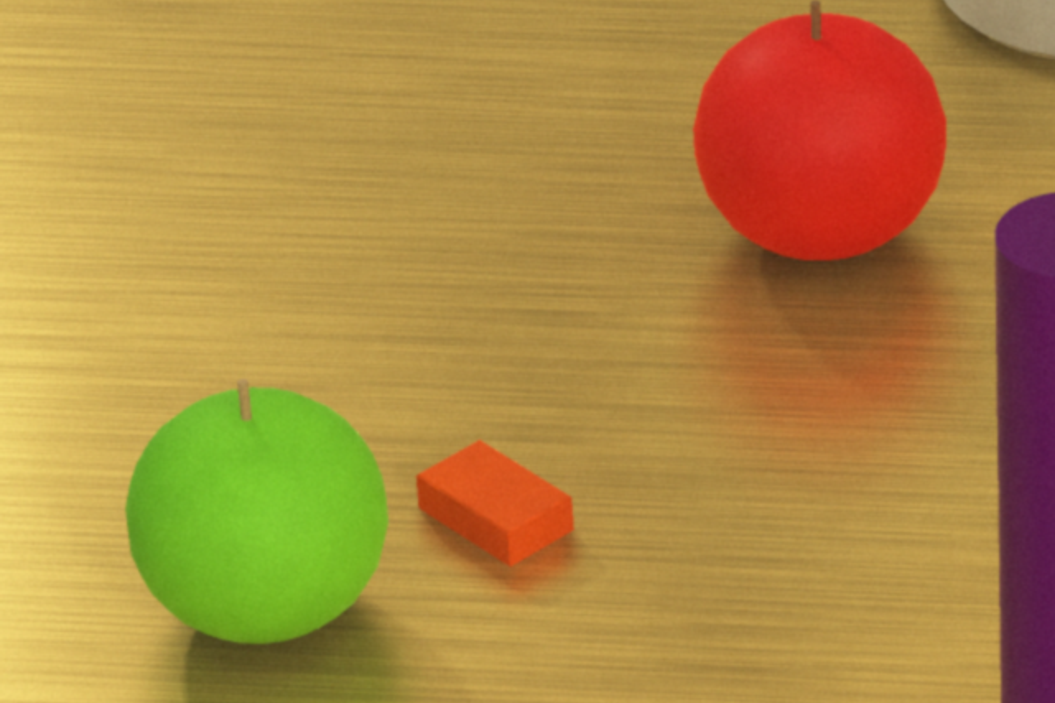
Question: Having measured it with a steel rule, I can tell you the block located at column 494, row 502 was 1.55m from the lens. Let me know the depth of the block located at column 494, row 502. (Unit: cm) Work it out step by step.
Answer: Depth ≈ 155.0 cm (your figure)
There's nothing to calculate: the depth is 155.0 cm.
